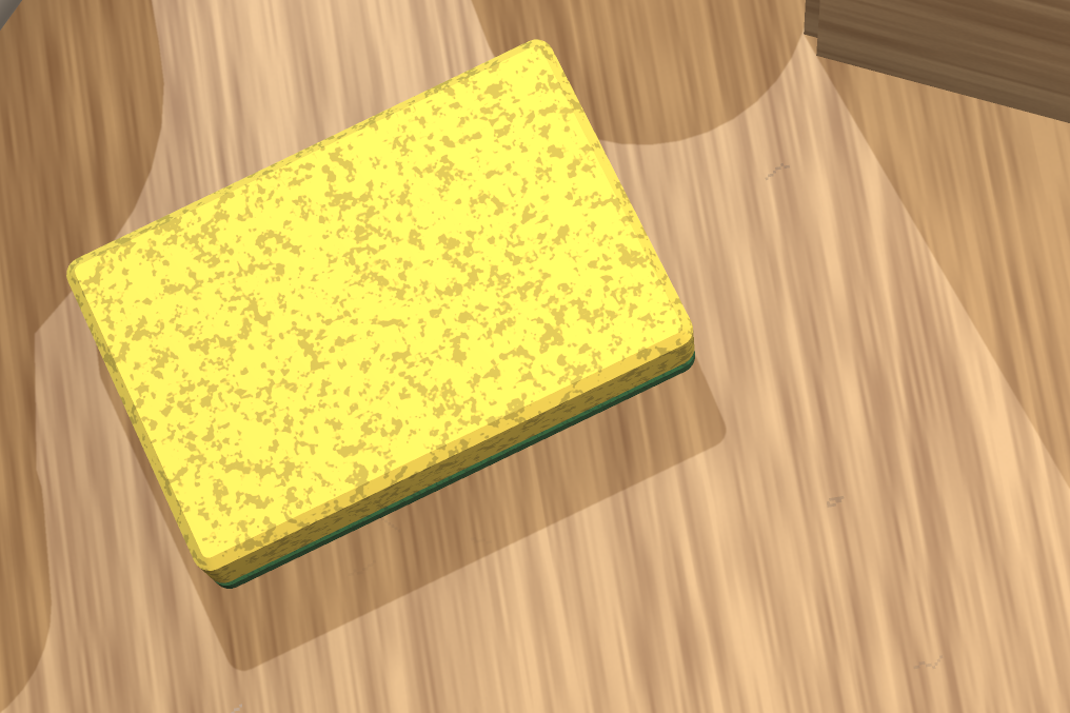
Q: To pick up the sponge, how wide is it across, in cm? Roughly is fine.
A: It's about 7 cm across.
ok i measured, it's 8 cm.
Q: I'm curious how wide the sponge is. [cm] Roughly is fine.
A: 8 cm wide.
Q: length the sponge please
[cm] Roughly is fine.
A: It's 12 cm long.
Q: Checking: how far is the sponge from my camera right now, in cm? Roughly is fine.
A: The depth is 66 cm.
